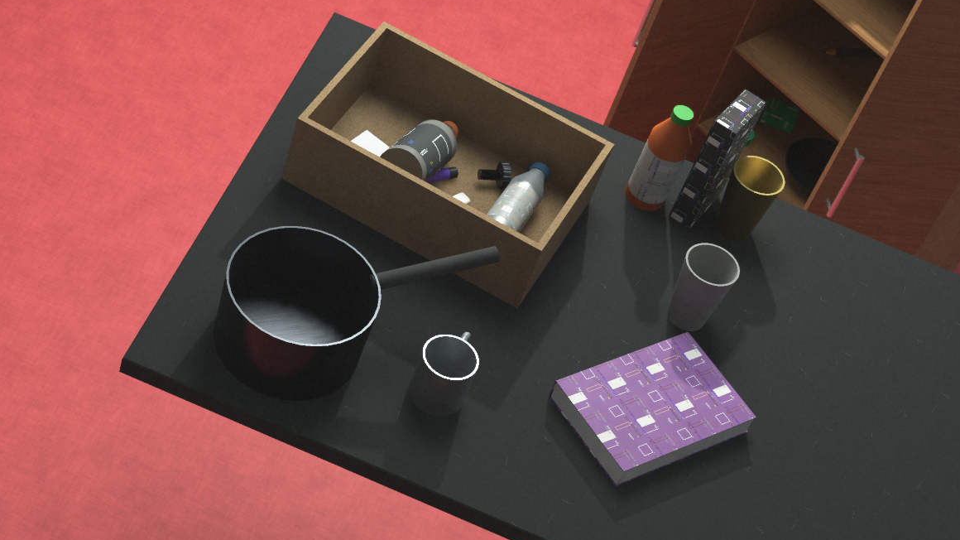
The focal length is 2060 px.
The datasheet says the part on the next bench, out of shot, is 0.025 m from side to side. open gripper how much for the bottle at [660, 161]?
about 0.06 m

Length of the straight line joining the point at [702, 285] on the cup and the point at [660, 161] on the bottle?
about 0.24 m

